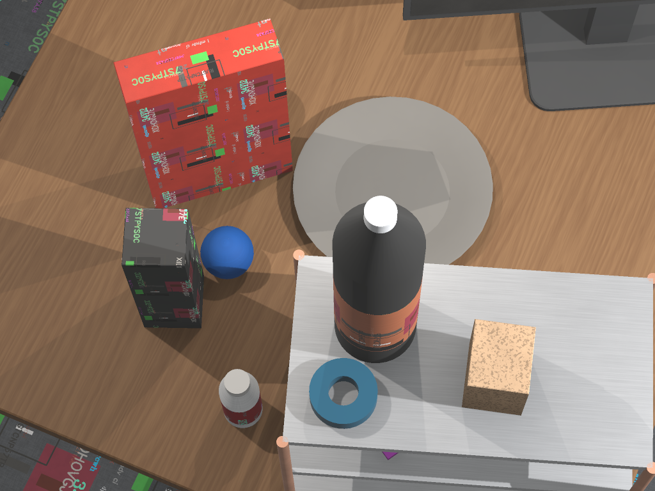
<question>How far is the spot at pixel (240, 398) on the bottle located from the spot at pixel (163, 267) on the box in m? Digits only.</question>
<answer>0.19</answer>
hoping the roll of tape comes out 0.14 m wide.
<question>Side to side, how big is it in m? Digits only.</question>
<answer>0.07</answer>
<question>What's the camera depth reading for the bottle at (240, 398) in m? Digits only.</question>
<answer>1.88</answer>
